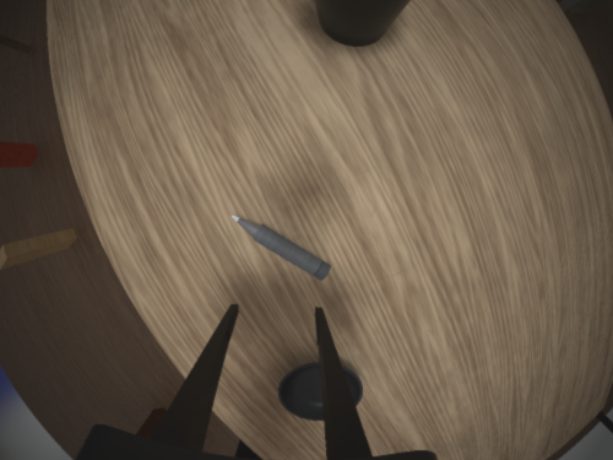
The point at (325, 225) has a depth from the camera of 8.8 in.
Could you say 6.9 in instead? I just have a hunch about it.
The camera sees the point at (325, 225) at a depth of 8.8 in.
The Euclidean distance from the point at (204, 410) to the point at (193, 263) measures 6.7 in.
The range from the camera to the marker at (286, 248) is 8.4 in.
